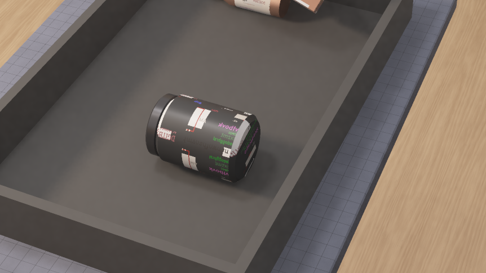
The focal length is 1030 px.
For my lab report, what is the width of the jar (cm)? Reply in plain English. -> The physical width of the jar comes out to 8cm.
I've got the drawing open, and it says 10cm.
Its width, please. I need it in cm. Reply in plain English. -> Width-wise, the jar comes in at 10cm.
